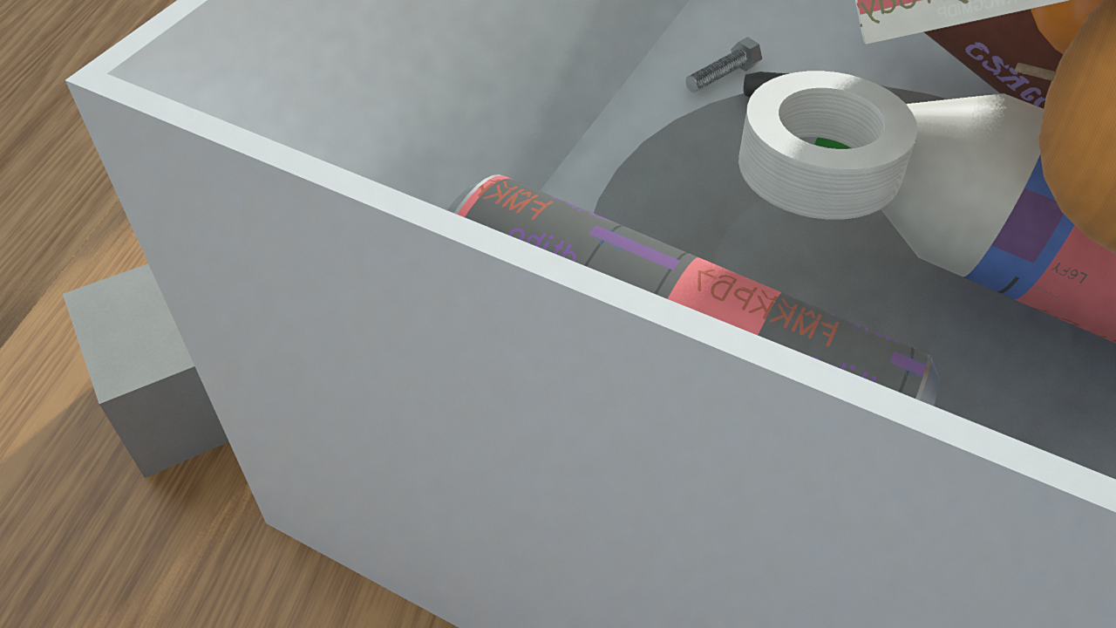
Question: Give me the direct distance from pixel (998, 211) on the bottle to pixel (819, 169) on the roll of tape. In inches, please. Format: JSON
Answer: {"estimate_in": 2.6}

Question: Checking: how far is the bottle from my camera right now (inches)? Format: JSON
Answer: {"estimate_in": 11.8}

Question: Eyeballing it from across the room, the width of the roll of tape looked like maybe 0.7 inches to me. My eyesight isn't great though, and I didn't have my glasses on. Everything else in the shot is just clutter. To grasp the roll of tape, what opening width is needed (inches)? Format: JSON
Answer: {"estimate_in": 1.9}

